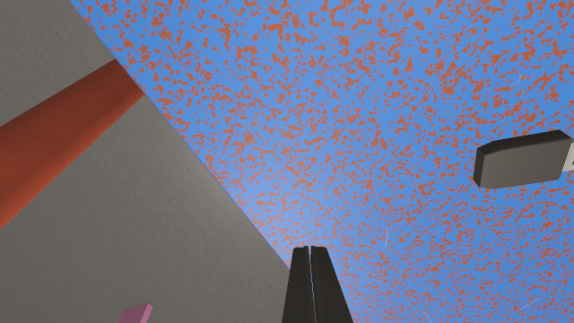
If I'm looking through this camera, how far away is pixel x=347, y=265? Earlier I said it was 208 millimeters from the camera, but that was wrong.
Approx. 173 millimeters.

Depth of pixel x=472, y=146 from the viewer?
Approx. 126 millimeters.

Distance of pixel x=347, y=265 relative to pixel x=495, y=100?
Approx. 110 millimeters.

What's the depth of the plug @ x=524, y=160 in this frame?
Approx. 120 millimeters.

